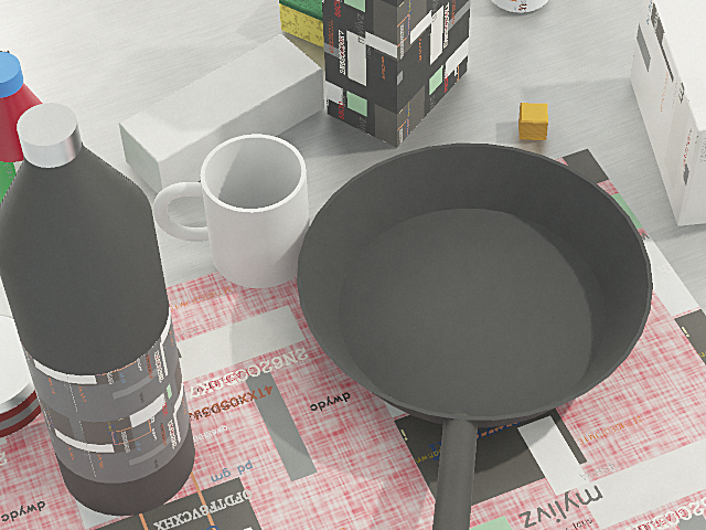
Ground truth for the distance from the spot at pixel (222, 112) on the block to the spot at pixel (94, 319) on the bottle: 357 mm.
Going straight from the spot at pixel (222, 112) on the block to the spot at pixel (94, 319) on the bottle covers 357 mm.
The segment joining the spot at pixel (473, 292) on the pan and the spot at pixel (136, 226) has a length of 338 mm.
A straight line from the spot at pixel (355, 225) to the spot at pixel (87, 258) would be 338 mm long.
